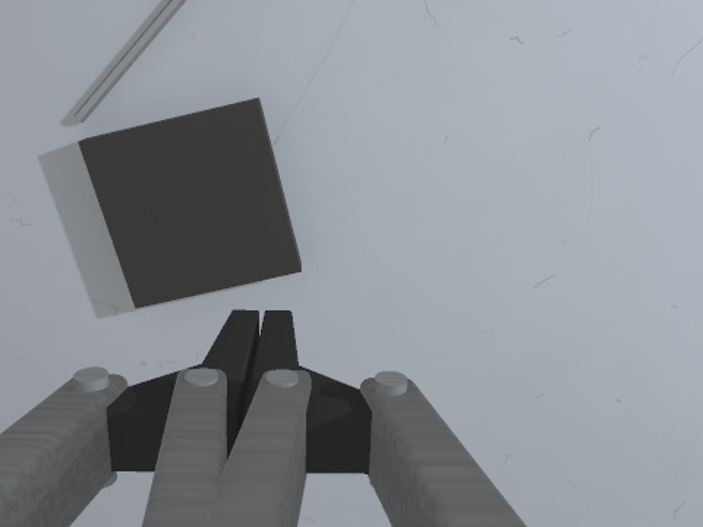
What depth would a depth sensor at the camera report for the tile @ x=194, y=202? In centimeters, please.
20.2 cm
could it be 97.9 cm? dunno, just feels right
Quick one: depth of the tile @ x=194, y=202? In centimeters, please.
20.2 cm
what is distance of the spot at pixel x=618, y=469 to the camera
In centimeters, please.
24.9 cm
